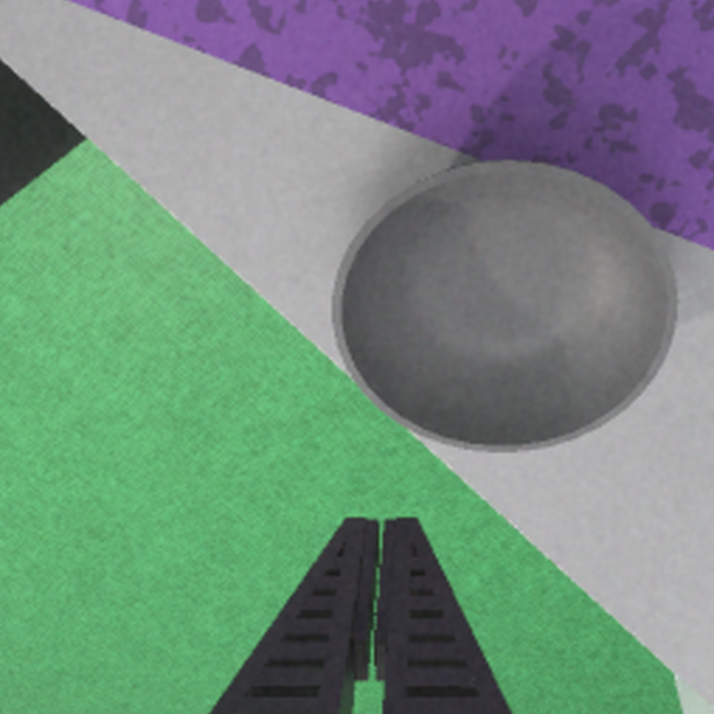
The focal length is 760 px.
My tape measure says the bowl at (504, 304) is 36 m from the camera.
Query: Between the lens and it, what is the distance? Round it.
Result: That 36 m doesn't fit this picture. I'd estimate 0.26 m.
